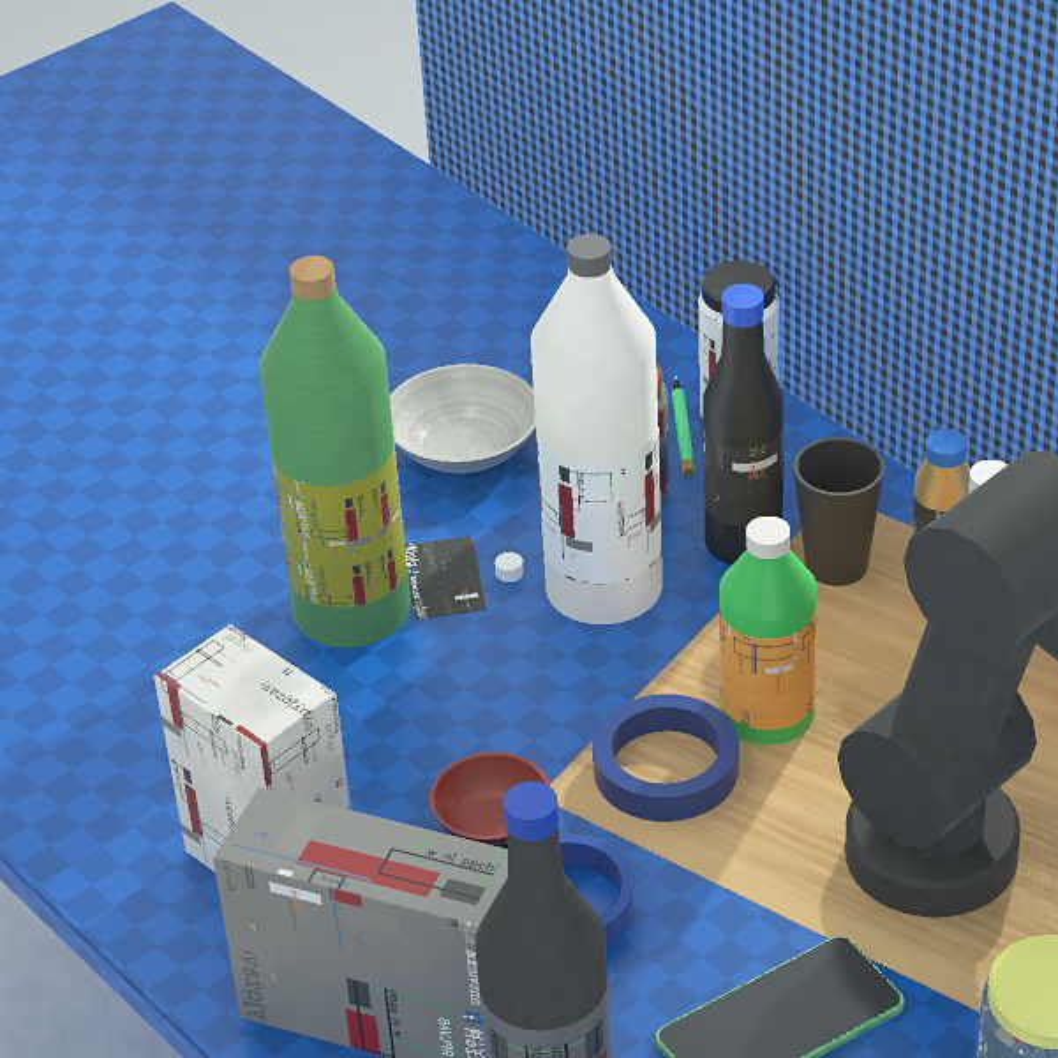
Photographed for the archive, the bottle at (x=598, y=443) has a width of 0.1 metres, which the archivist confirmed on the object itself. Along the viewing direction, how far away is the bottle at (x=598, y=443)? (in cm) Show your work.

Real span = 10.0 cm (from the question)
Edge pixels: (537, 431), (657, 427)
Span in the image = √((657 - 537)² + (431 - 427)²) = 120 px
Focal length ≈ 2970 px
Depth = focal length × real span / span in the image = 2970 × 10.0 / 120 = 247.5 cm
